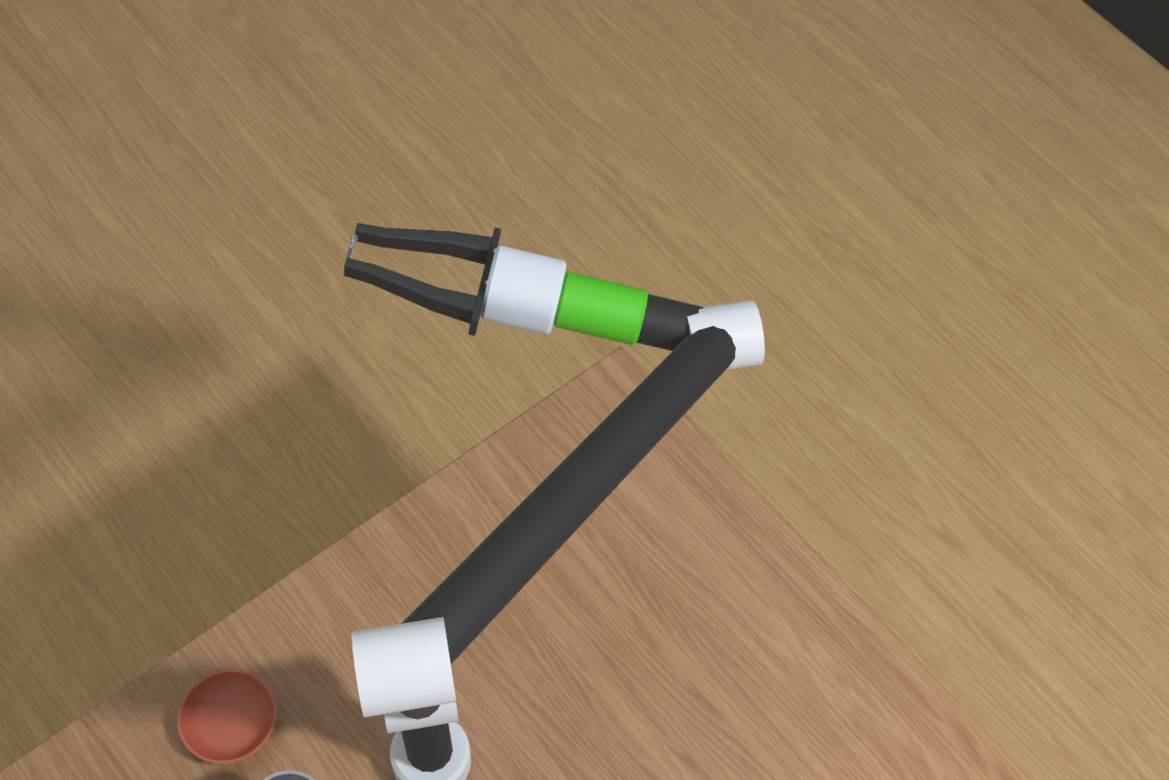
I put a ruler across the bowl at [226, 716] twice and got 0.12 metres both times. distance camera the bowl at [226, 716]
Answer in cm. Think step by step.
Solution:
True size ≈ 12.0 cm (from the question)
Endpoints: (177, 716), (276, 716)
Apparent size = 276 - 177 = 99 px
Focal length ≈ 1800 px
Distance from the camera = focal length × true size / apparent size = 1800 × 12.0 / 99 = 218.2 cm
